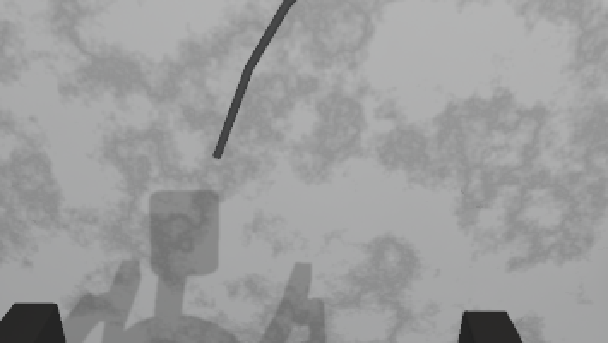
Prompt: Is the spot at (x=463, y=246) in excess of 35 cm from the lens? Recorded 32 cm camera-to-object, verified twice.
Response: no

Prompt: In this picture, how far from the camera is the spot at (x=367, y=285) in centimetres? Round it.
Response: 33 cm

